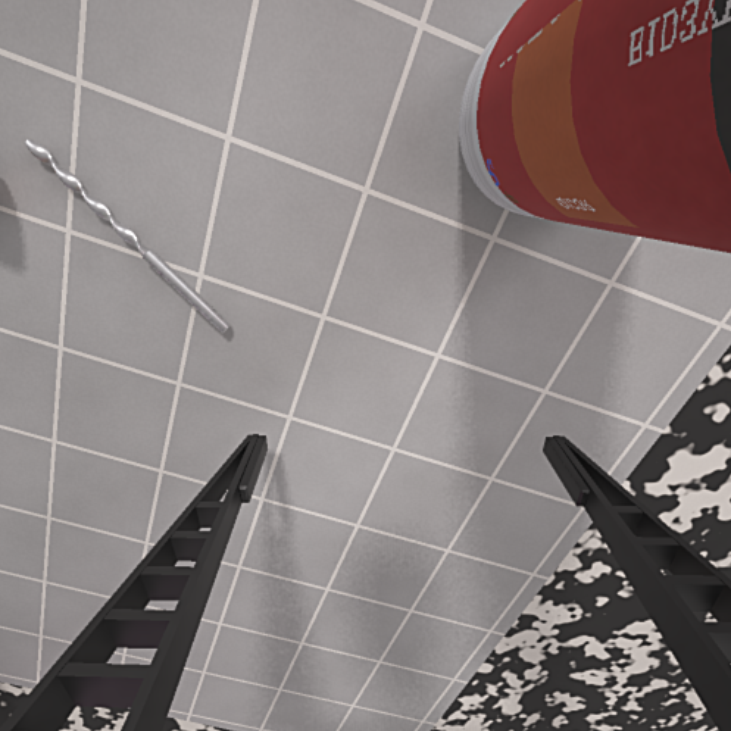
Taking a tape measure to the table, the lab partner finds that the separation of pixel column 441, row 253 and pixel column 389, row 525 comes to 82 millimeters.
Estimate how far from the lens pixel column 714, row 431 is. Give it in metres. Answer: 0.11 m.
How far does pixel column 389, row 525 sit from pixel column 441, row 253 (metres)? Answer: 0.082 m.
